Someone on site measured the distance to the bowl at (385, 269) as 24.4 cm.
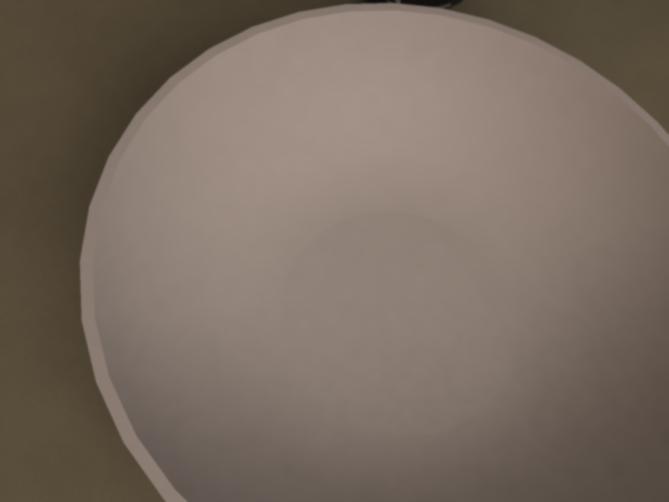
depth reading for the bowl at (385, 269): 24.4 cm
